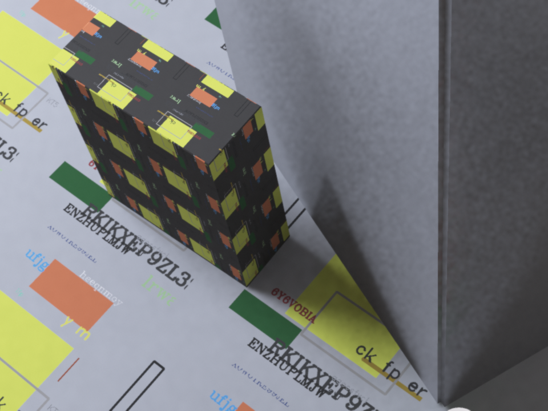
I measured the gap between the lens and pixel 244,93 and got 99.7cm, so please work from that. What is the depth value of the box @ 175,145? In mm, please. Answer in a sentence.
The camera is separated from the box @ 175,145 by 823 mm.
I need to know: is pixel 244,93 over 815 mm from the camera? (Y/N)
Y
